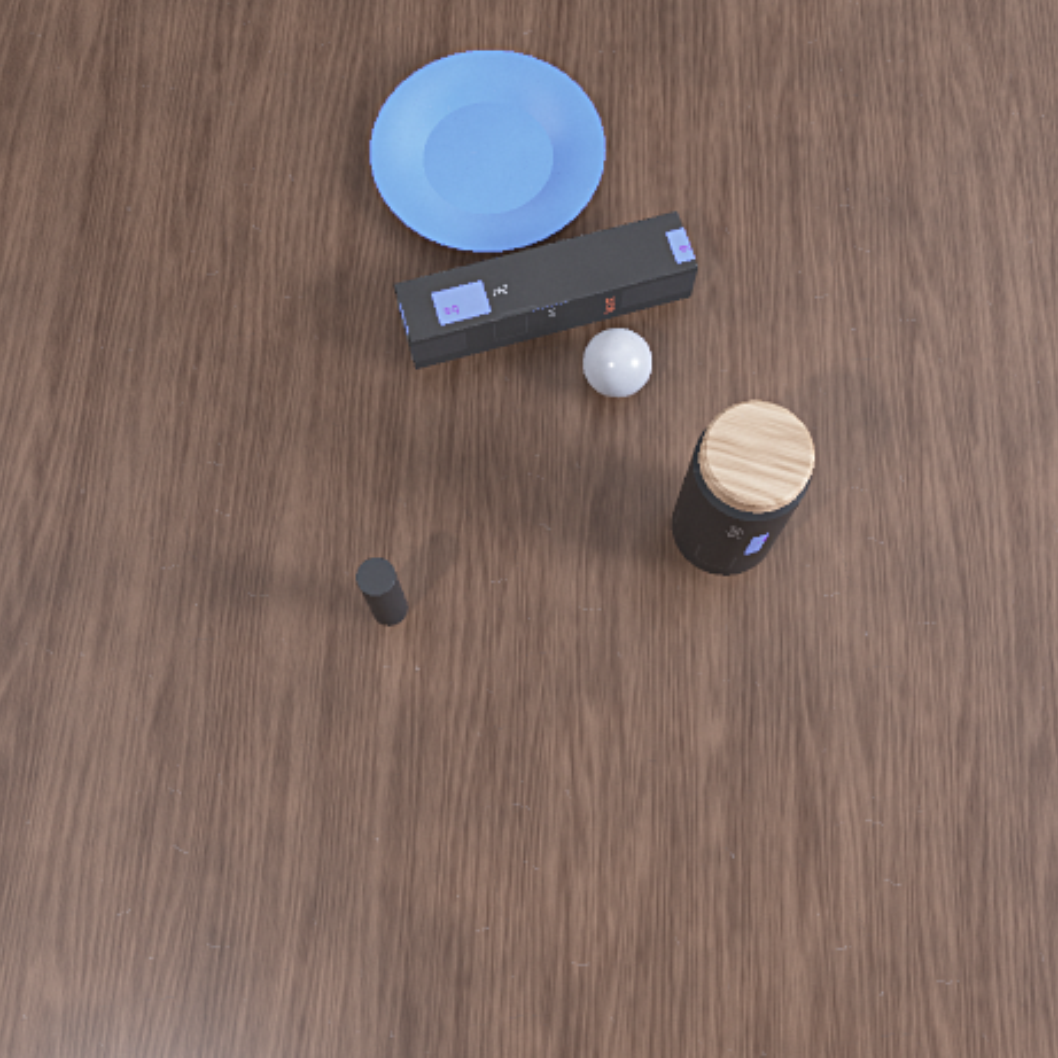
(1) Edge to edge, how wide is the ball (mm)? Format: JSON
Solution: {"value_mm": 40}
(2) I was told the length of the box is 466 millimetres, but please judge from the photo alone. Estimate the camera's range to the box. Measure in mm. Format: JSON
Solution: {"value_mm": 774}
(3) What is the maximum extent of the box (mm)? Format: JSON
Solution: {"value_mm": 184}
